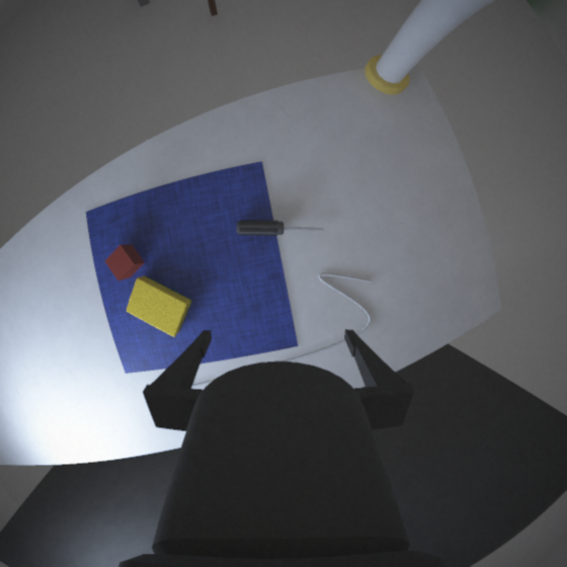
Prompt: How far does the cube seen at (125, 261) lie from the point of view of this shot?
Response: I'd estimate 0.395 meters.

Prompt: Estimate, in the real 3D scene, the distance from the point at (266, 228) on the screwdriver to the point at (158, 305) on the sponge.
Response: My estimate is 0.215 meters.

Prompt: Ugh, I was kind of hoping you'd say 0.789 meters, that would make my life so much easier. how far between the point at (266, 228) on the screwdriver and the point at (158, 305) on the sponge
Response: Looks like 0.215 meters.

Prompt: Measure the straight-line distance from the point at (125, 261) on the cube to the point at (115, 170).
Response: 0.18 meters

